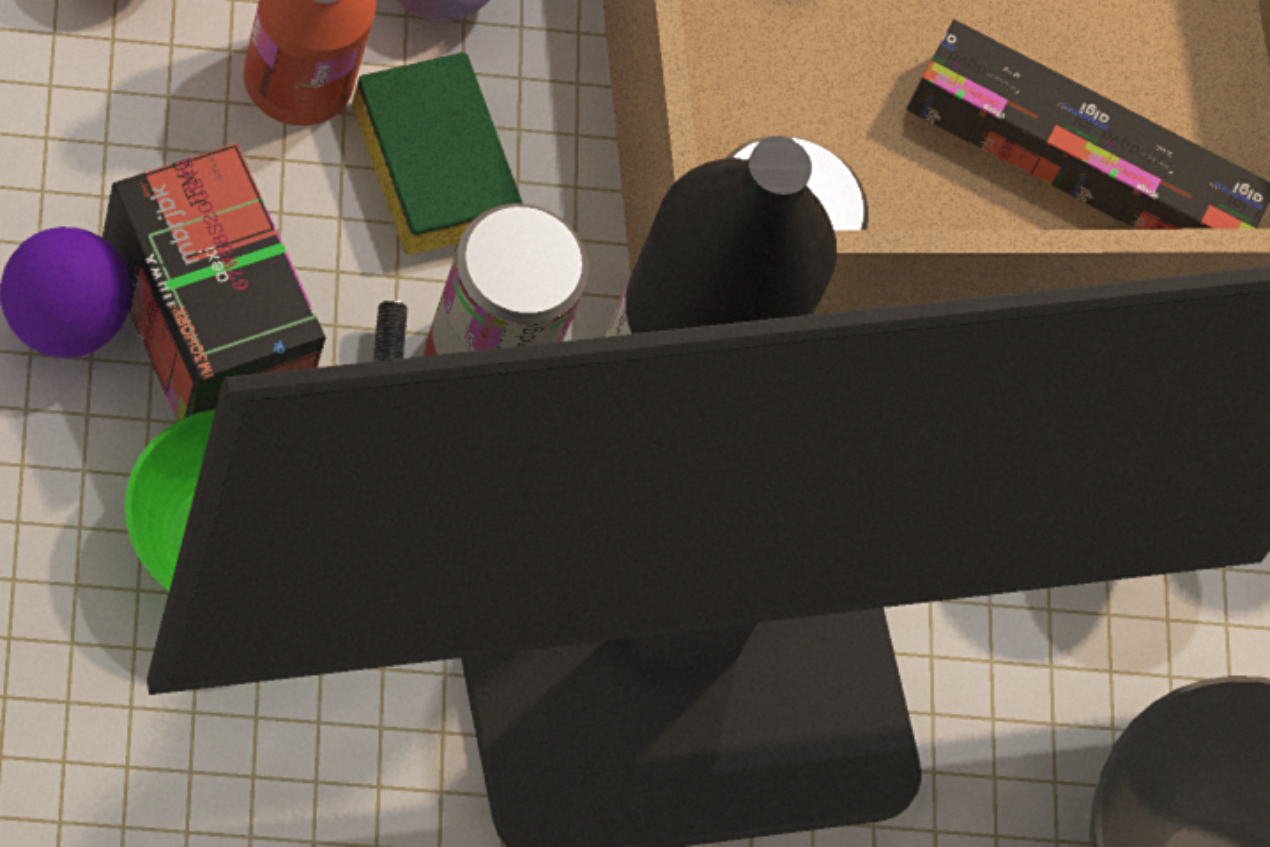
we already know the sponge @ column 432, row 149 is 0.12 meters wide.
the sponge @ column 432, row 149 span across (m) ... 0.12
